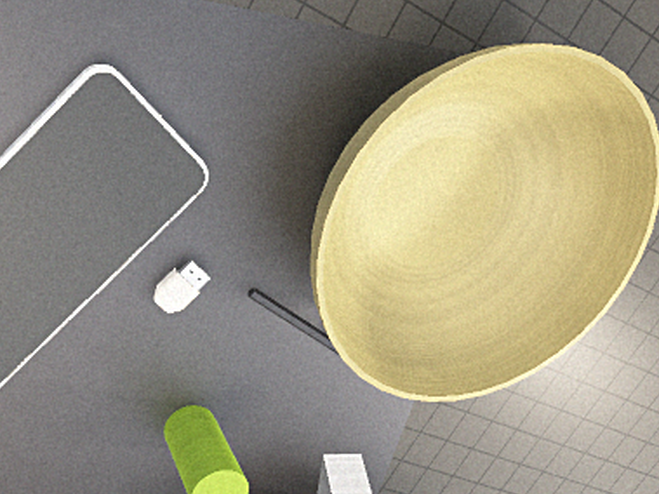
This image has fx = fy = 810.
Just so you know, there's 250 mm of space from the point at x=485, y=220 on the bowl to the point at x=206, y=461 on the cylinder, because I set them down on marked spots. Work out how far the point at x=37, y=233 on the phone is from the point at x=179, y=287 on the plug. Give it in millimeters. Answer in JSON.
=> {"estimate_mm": 96}
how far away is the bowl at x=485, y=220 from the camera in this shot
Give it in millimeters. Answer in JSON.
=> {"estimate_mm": 582}
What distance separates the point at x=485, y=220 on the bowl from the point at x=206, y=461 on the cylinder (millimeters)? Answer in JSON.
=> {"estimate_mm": 250}
